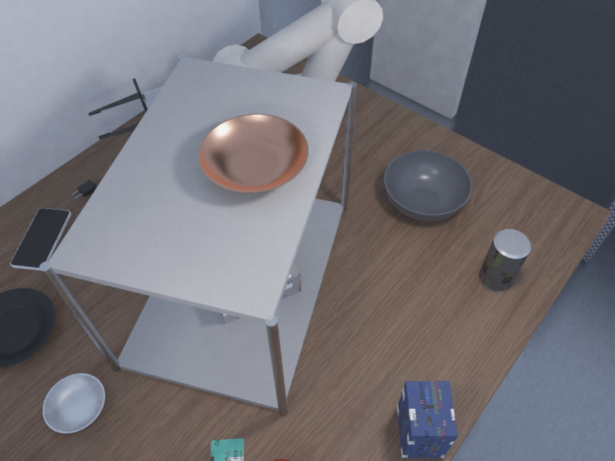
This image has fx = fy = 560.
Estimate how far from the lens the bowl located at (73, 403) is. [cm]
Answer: ~95.6 centimeters
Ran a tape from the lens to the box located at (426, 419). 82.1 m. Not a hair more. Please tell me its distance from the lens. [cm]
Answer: I think there's been a mix-up: it looks like 82.1 centimeters, not 82.1 m.
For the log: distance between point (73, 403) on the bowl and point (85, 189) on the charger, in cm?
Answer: ~48.3 centimeters
